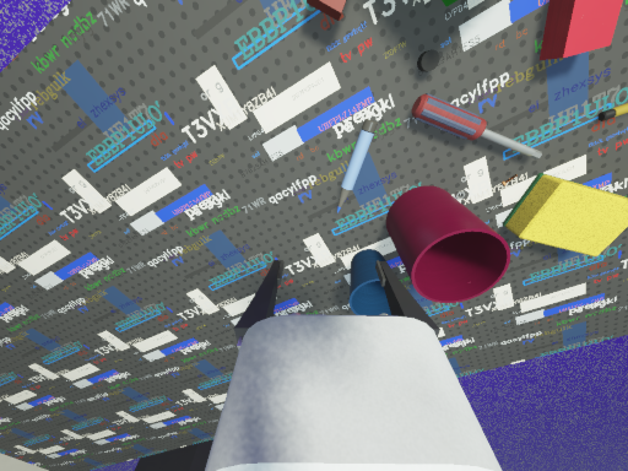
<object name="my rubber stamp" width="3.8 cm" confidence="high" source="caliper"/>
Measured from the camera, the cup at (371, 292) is 35.5 cm away.
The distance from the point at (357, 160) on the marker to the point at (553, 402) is 250.5 cm.
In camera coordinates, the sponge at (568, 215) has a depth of 28.9 cm.
